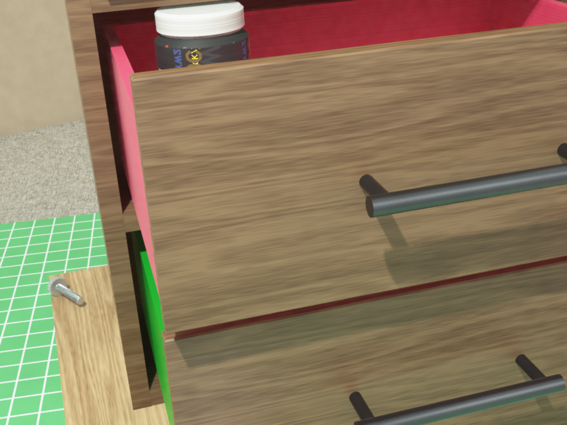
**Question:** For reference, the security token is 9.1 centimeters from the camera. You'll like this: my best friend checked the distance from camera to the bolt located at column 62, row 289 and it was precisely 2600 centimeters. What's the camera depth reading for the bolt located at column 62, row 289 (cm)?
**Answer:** That 2600 centimeters doesn't fit this picture. I'd estimate 78 centimeters.

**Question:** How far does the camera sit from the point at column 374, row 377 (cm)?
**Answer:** around 49.1 centimeters

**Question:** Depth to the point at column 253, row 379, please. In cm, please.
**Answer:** around 46.6 centimeters

